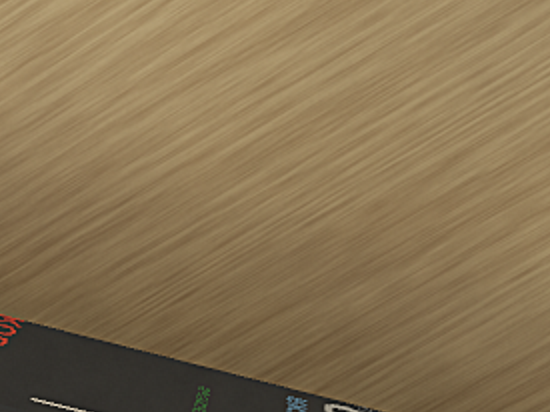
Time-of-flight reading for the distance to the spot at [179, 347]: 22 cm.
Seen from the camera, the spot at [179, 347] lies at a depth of 22 cm.
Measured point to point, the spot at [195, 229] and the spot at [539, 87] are 8.3 cm apart.
